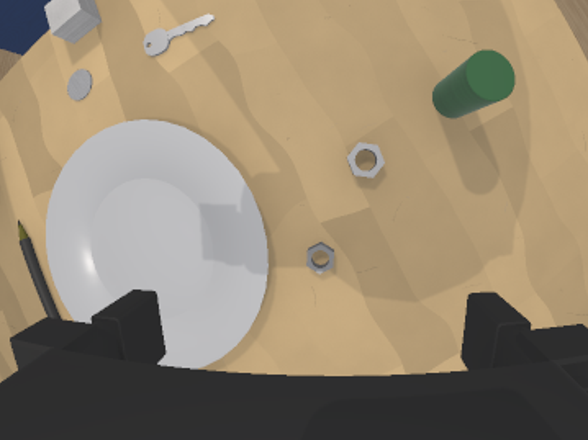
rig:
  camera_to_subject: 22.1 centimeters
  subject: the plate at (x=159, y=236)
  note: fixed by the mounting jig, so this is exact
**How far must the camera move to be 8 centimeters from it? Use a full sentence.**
That would be 14.1 centimeters.

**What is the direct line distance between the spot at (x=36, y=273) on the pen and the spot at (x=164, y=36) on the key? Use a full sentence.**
The segment joining the spot at (x=36, y=273) on the pen and the spot at (x=164, y=36) on the key has a length of 18.5 centimeters.

